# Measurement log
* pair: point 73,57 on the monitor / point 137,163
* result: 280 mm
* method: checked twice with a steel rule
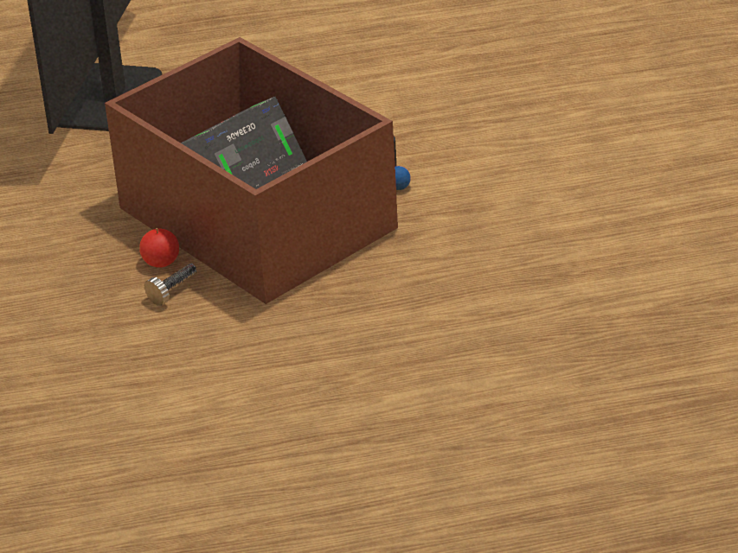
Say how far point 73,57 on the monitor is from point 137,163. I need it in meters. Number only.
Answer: 0.28
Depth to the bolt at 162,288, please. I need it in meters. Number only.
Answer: 3.17
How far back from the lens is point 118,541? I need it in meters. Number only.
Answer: 2.8
